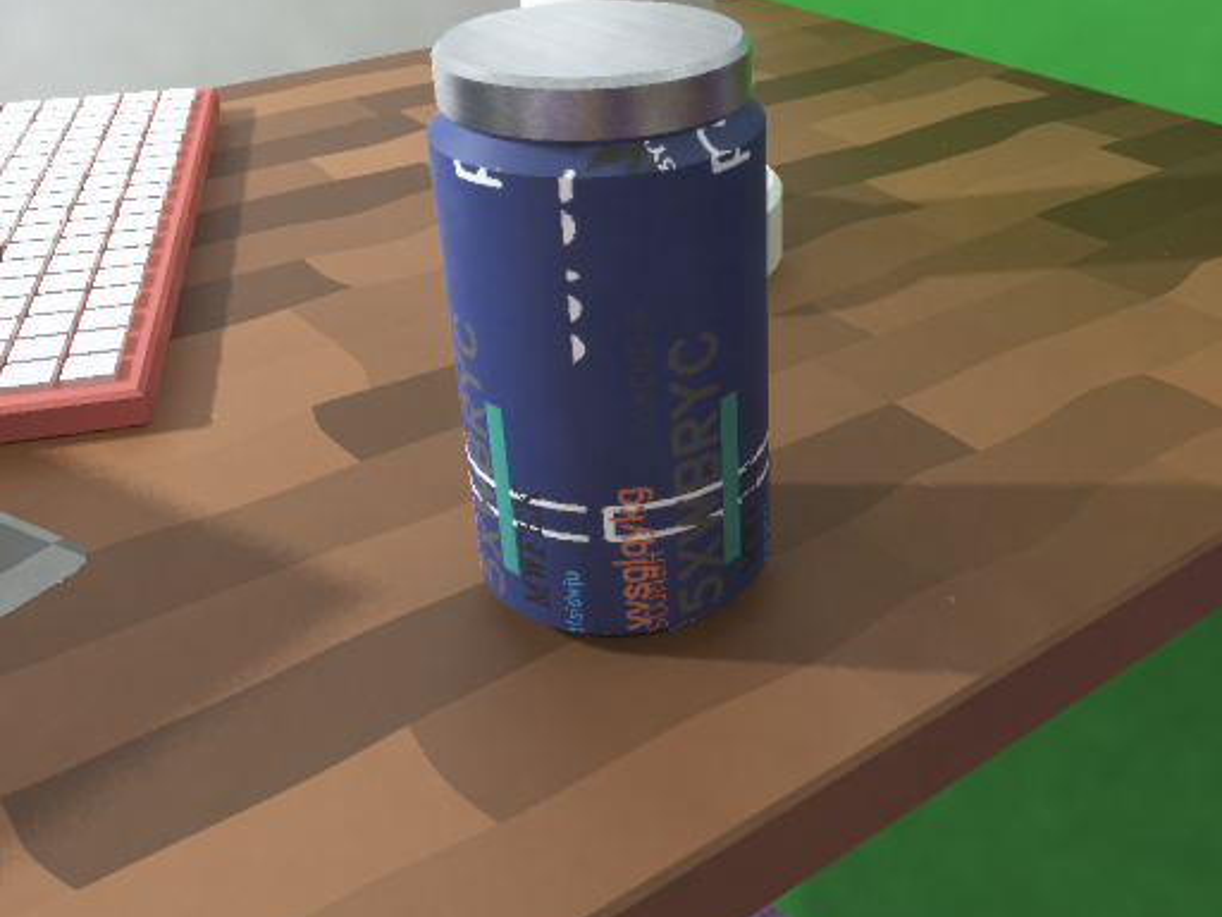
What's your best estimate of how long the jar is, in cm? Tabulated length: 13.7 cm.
13.7 cm.
